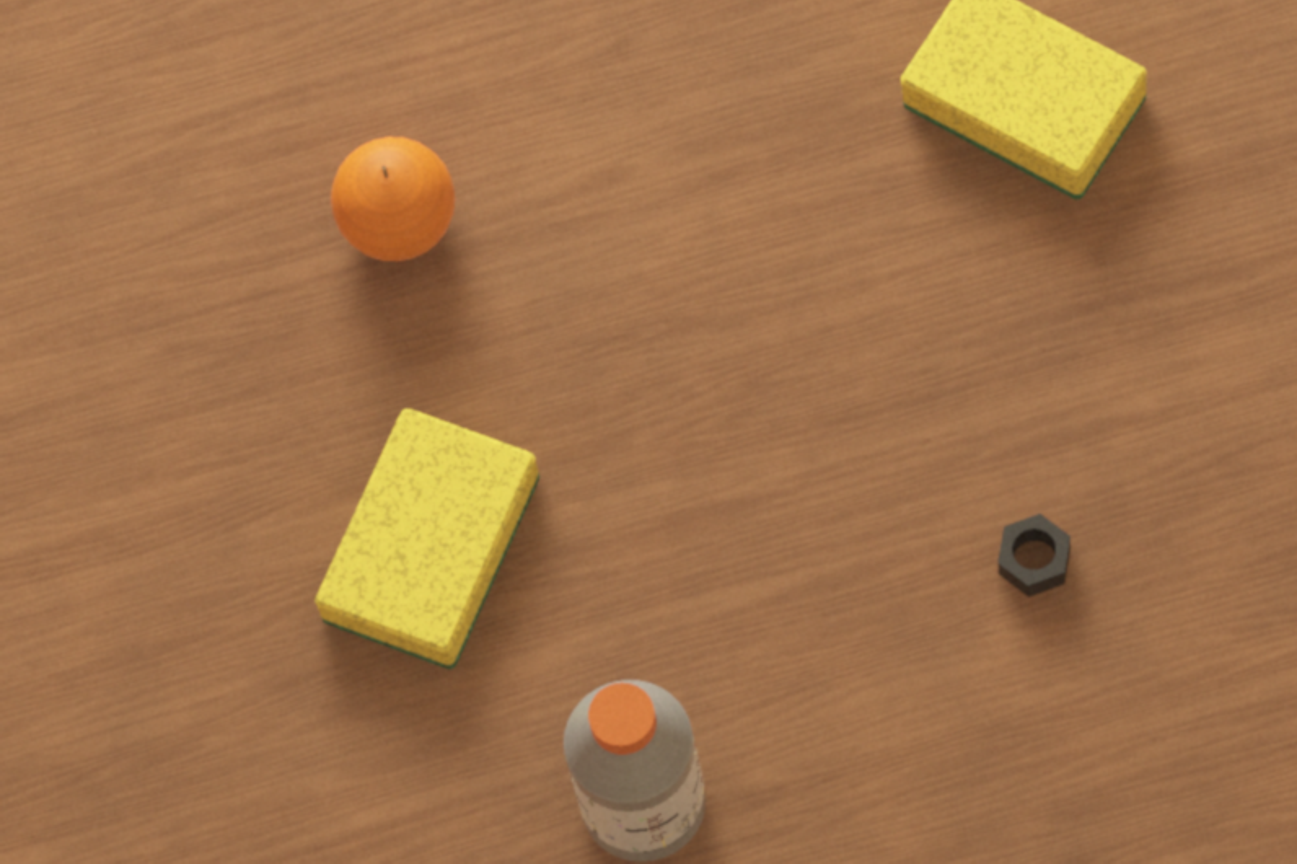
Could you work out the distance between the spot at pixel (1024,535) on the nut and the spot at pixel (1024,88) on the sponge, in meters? 0.23
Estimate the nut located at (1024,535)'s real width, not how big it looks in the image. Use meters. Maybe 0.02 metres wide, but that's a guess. 0.03
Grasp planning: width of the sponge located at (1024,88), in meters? 0.07
